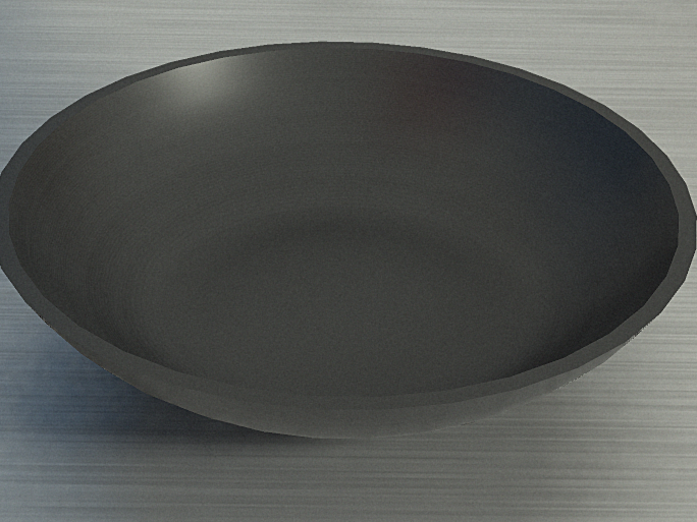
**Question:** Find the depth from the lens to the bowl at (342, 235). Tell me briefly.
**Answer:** That's 314 mm.

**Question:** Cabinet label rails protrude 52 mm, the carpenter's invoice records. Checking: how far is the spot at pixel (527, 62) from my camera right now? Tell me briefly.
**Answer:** Looks like 386 mm.

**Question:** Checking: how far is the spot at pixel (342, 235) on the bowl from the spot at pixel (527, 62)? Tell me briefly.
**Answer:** About 93 mm apart.

